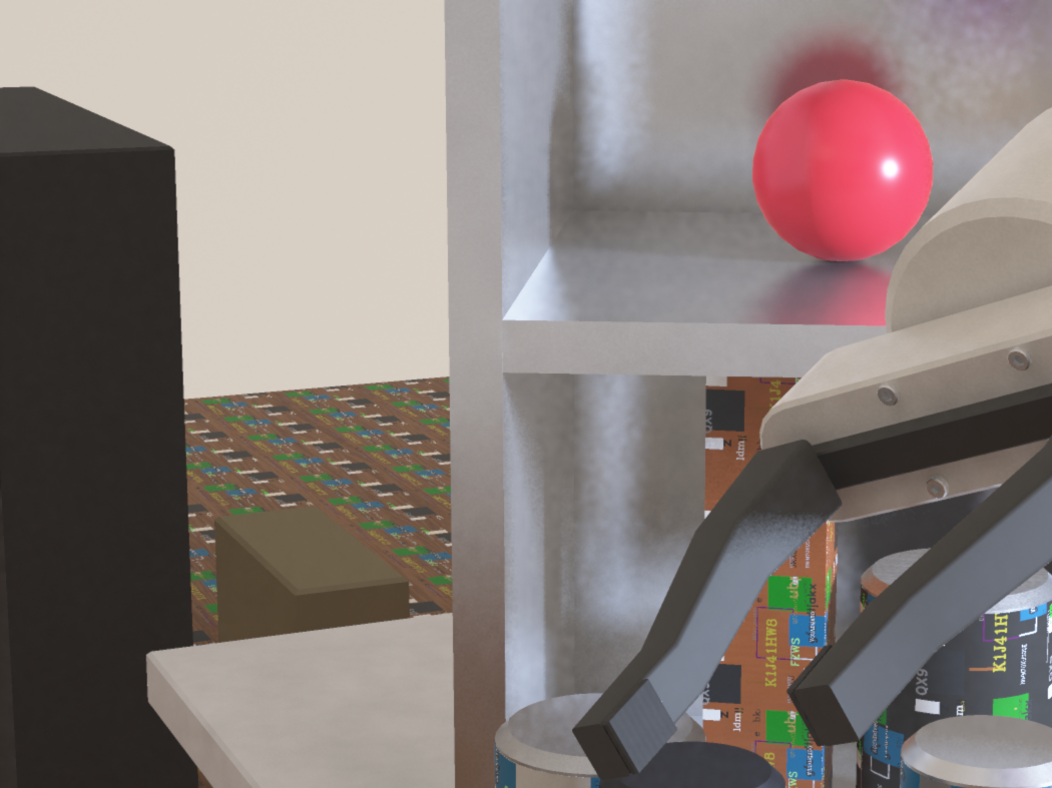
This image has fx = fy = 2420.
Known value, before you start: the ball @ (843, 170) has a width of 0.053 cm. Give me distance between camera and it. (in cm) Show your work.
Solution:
0.053 cm can't be right, so I'll go by the picture.
Actual size ~ 6.5 cm
Endpoints: (752, 170), (932, 170)
Size in pixels = 932 - 752 = 180 px
Distance from the camera = focal length * actual size / size in pixels = 2420 * 6.5 / 180 = 87.4 cm
